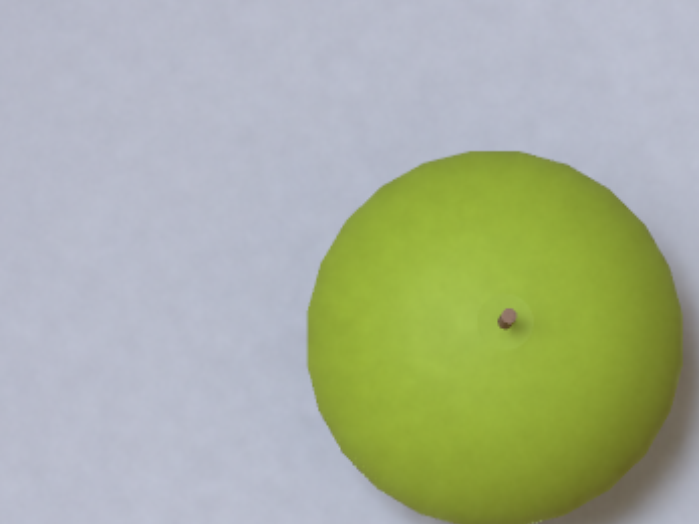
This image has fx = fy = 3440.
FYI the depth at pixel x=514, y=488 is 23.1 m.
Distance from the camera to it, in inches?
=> I think there's been a mix-up: it looks like 23.1 in, not 23.1 m.
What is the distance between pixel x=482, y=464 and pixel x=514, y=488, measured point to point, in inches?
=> 0.3 in
